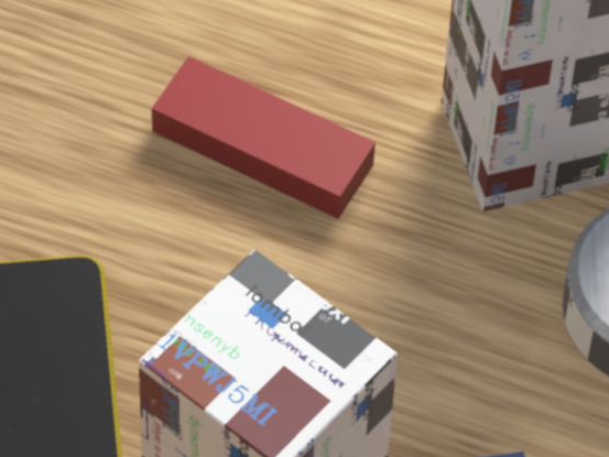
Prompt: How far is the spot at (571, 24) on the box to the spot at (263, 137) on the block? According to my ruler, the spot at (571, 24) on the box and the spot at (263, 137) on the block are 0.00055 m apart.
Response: Roughly 0.17 m. The 0.00055 m figure must have the wrong number or unit.

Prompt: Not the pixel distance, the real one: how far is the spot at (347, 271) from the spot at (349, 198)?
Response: 0.04 m.

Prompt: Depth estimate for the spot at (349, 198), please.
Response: 1.46 m.

